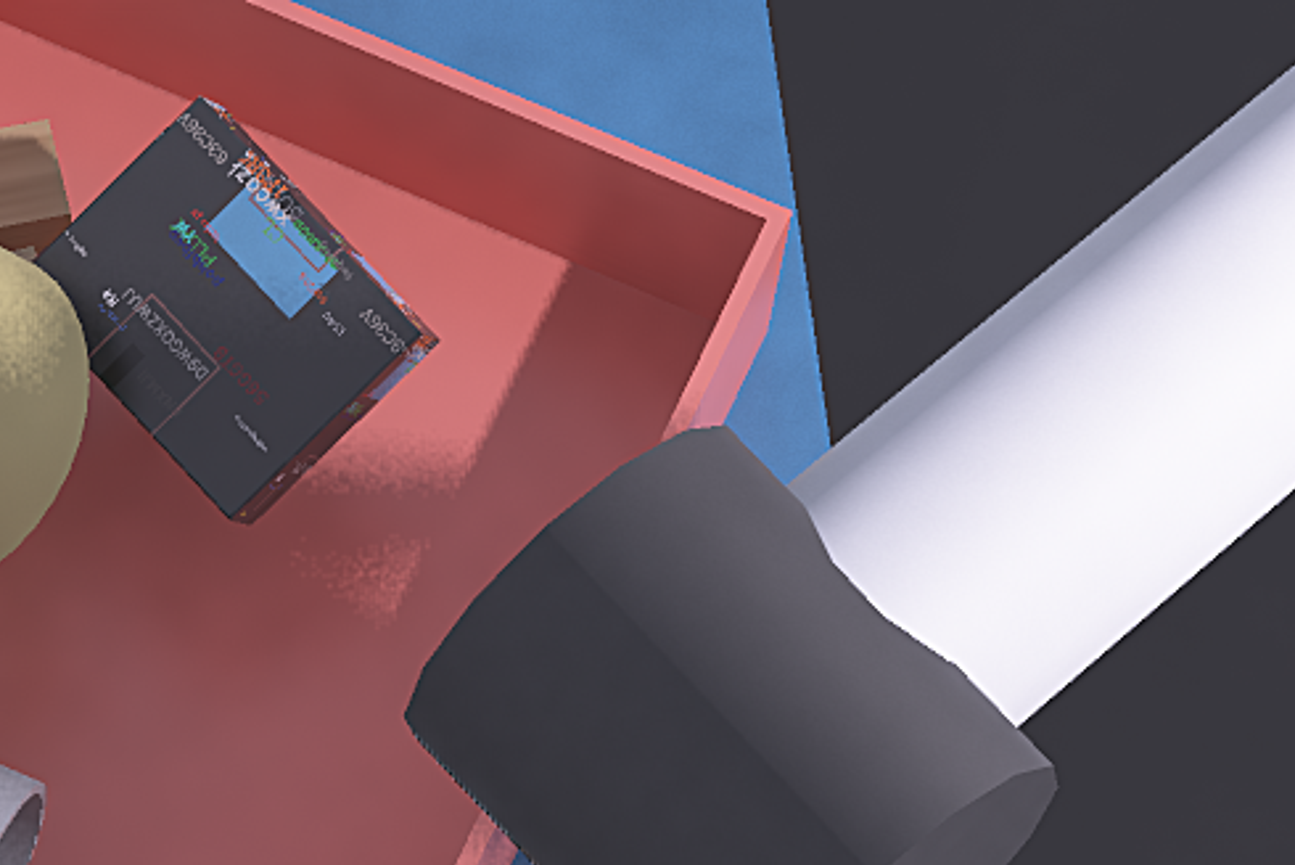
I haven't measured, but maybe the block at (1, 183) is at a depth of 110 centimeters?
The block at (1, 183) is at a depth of 210 centimeters.
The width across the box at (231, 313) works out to 9 centimeters.
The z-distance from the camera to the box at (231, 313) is 201 centimeters.
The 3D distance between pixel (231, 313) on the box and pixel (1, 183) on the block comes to 11 centimeters.
